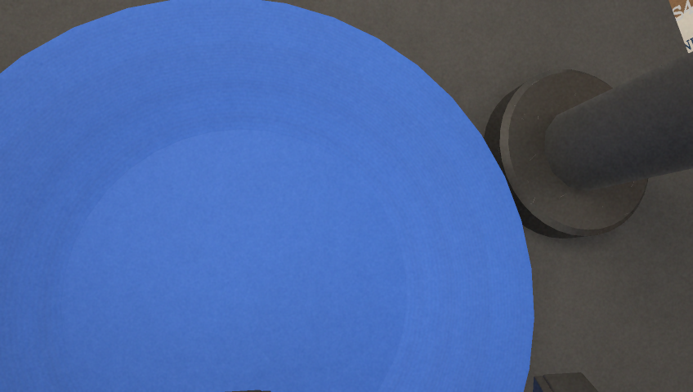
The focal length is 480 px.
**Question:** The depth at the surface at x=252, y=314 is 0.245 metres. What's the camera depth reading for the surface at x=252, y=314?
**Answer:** 0.245 metres.

